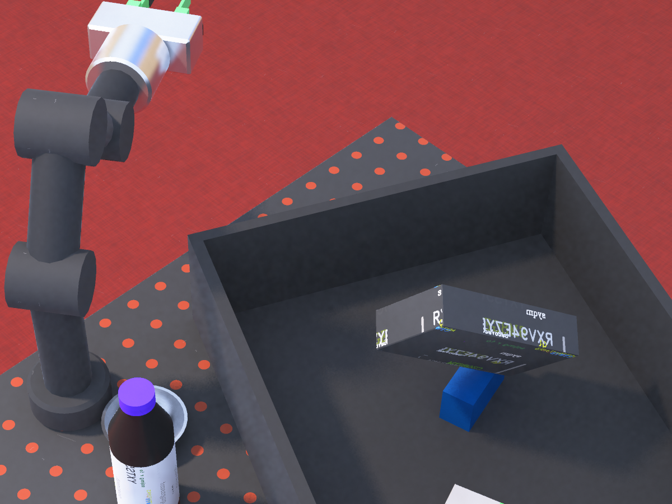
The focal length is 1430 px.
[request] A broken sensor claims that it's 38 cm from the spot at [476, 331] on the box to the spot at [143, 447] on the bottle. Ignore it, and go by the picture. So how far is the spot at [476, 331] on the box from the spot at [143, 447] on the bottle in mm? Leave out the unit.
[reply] 299
